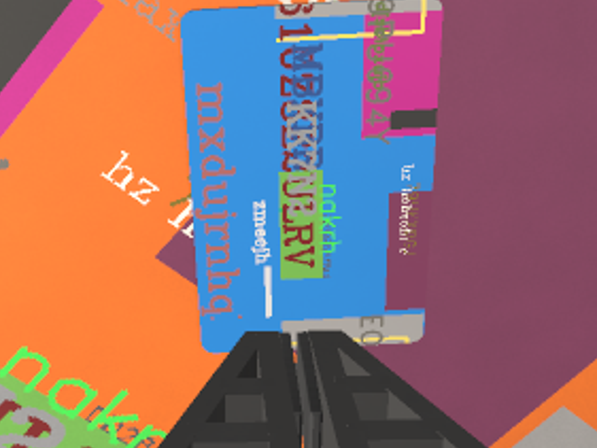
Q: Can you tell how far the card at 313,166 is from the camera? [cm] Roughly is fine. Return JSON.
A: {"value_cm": 21}
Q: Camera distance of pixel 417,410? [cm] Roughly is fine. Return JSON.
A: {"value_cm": 10}
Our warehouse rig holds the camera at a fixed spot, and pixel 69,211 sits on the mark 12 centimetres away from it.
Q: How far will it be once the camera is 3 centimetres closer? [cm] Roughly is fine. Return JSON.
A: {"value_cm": 9}
